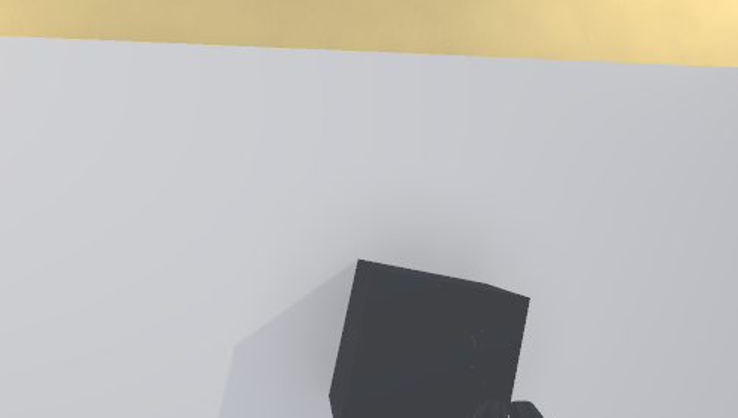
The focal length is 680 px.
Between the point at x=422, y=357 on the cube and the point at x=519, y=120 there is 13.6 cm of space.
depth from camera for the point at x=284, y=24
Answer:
That's 32.4 cm.
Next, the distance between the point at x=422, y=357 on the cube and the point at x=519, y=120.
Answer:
It comes to 13.6 cm.
